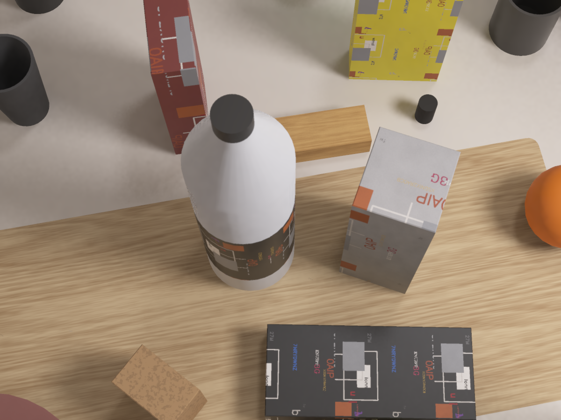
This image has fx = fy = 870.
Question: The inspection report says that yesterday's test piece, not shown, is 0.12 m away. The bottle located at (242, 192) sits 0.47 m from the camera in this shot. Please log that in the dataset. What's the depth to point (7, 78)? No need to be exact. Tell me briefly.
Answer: In camera coordinates, point (7, 78) has a depth of 0.68 m.

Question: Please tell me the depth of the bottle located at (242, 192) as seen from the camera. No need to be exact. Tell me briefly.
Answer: Along the camera's viewing axis, the bottle located at (242, 192) is 0.47 m out.

